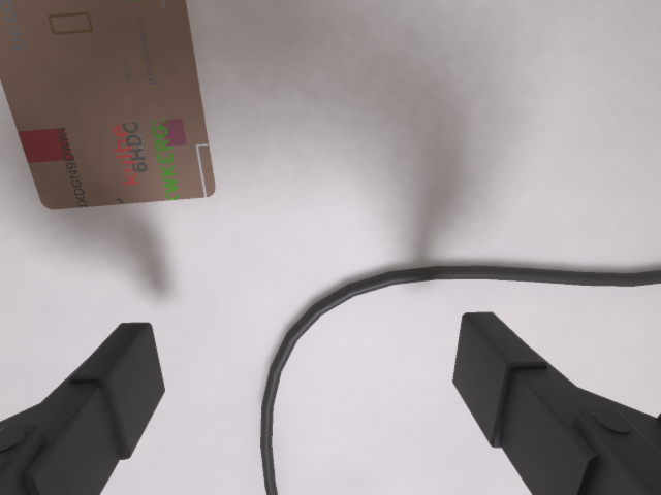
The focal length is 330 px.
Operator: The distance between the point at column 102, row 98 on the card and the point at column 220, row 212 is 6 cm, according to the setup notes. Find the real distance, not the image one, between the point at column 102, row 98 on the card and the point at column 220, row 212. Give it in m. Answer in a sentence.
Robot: The straight-line distance between the point at column 102, row 98 on the card and the point at column 220, row 212 is 0.06 m.
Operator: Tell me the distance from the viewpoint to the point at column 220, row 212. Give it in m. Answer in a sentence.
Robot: The camera is separated from the point at column 220, row 212 by 0.139 m.
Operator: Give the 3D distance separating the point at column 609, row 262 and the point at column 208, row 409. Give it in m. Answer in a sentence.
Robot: The distance from the point at column 609, row 262 to the point at column 208, row 409 is 0.211 m.
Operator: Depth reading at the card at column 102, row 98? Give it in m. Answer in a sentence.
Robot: The card at column 102, row 98 sits 0.119 m from the camera.
